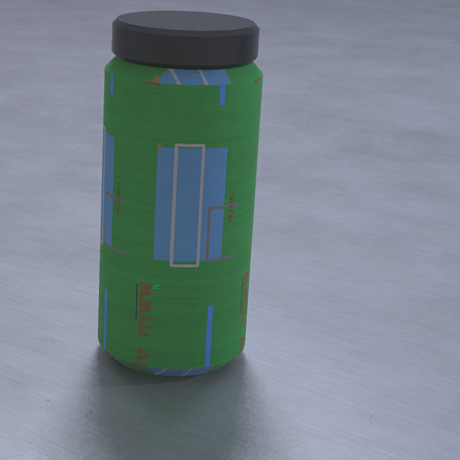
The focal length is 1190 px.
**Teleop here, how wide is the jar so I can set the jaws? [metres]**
0.063 meters

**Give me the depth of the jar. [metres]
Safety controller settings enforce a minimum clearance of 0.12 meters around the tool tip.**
0.466 meters

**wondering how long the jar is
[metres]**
0.15 meters

